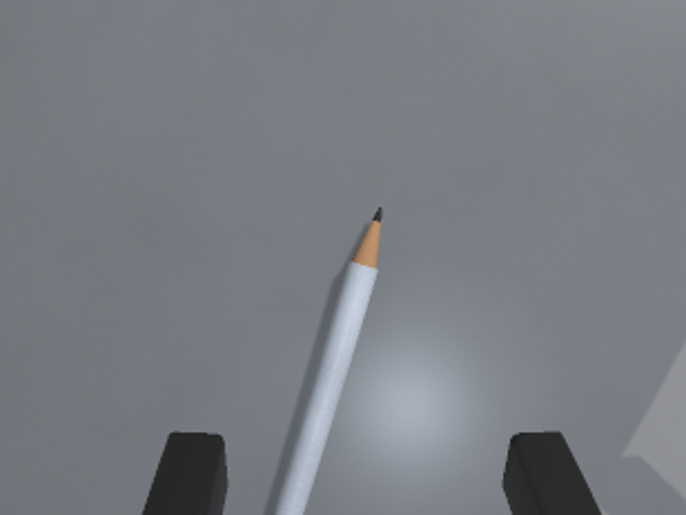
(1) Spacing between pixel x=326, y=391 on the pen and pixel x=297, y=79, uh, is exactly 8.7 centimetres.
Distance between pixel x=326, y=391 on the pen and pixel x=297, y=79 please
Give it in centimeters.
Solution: 8.7 centimetres.
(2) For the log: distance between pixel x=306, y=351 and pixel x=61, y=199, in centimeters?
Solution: About 8.5 centimetres.
